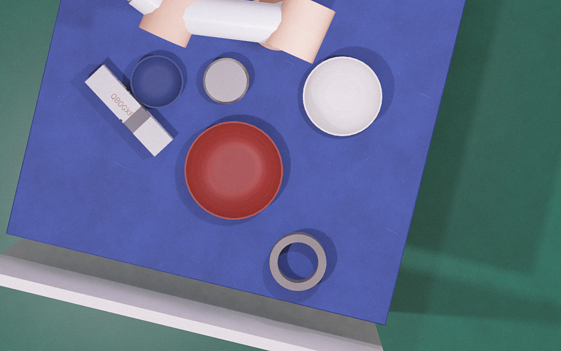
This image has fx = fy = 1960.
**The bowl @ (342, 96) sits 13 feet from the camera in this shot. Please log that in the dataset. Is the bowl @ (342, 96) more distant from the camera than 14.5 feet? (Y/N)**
N.

